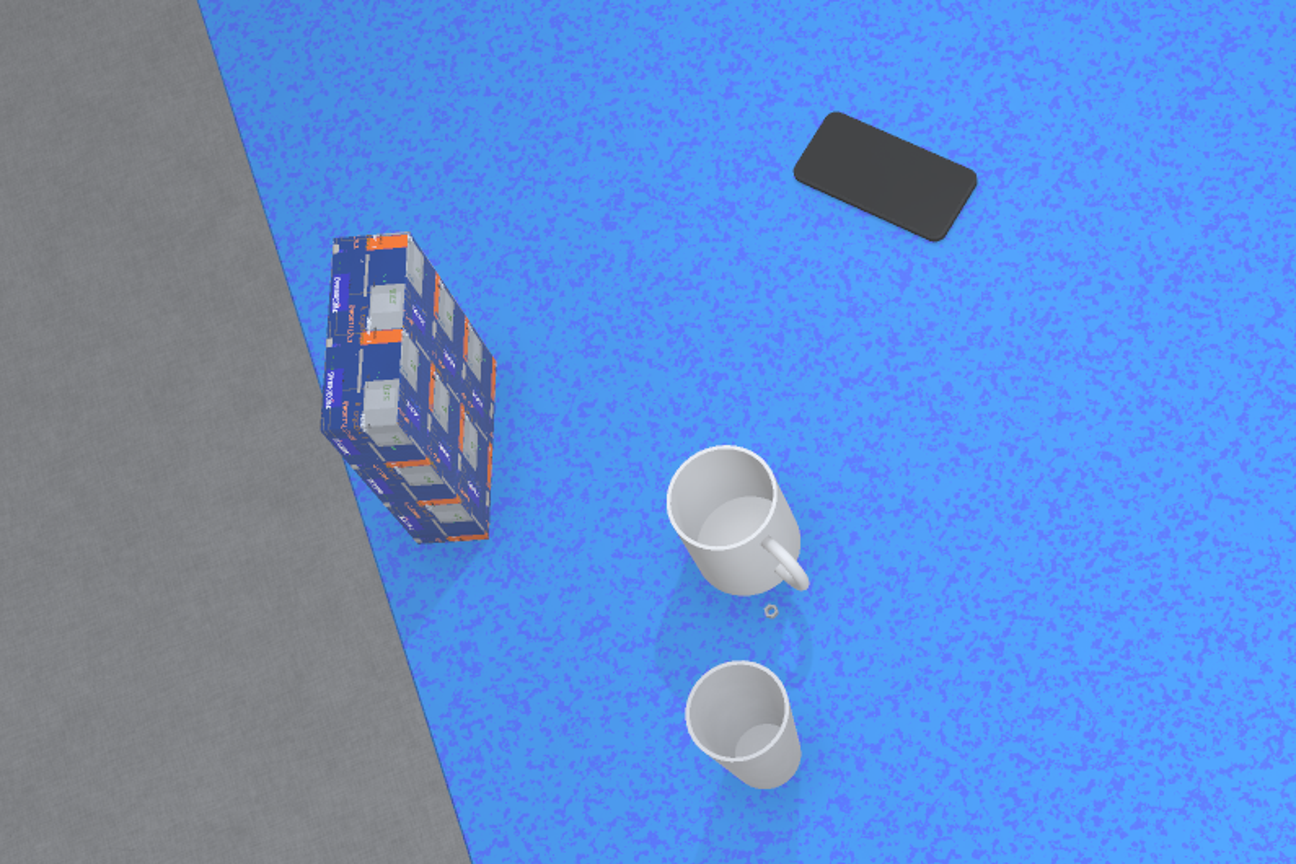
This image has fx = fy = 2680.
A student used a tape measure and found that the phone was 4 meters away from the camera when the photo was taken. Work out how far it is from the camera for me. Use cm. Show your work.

Depth = 400.0 cm (given)
There's nothing to calculate: the depth is 400.0 cm.
